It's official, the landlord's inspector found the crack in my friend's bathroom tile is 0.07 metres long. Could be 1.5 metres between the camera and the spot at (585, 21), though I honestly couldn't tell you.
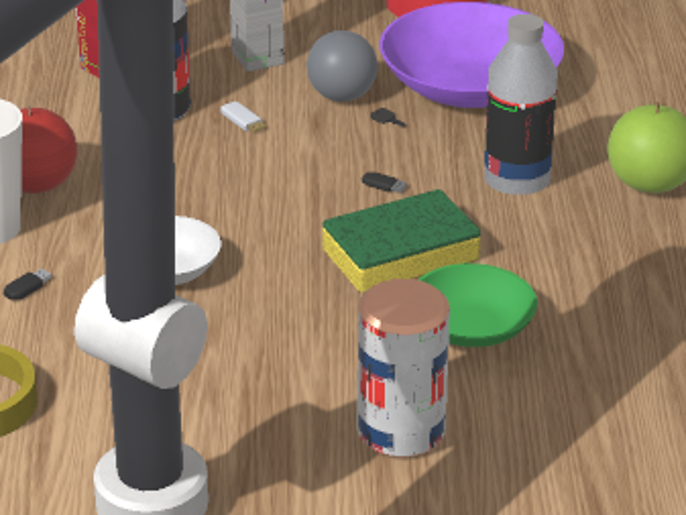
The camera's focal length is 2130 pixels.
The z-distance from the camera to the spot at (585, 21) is 2.14 metres.
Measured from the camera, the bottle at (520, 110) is 1.83 metres away.
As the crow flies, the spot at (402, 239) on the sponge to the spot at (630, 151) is 0.22 metres.
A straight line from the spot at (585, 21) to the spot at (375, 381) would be 0.71 metres long.
